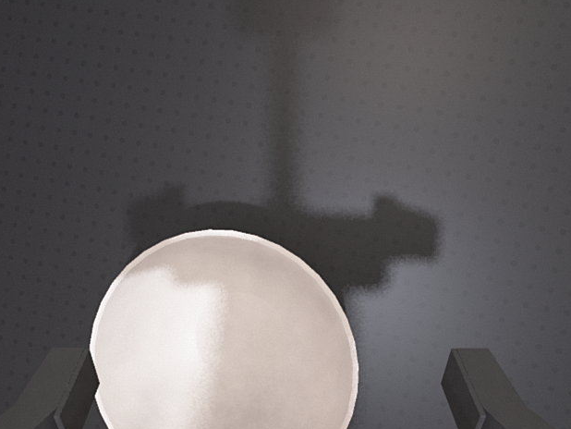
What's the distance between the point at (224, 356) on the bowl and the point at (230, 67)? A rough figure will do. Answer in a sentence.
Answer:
The Euclidean distance from the point at (224, 356) on the bowl to the point at (230, 67) measures 20 cm.
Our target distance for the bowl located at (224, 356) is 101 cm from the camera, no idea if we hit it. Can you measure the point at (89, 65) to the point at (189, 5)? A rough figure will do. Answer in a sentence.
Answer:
The direct distance between the point at (89, 65) and the point at (189, 5) works out to 8 cm.
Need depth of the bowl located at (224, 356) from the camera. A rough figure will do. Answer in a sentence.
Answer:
Along the camera's viewing axis, the bowl located at (224, 356) is 31 cm out.
